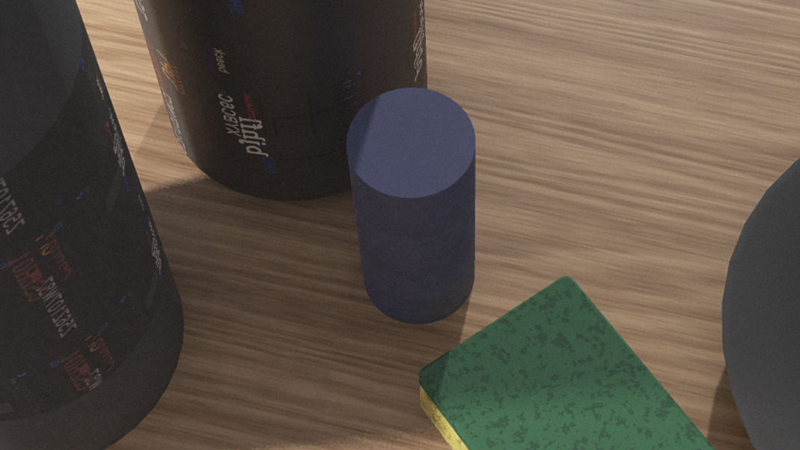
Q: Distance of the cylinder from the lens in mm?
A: 430 mm
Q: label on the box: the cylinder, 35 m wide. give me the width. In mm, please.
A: Roughly 35 mm. The 35 m figure must have the wrong number or unit.
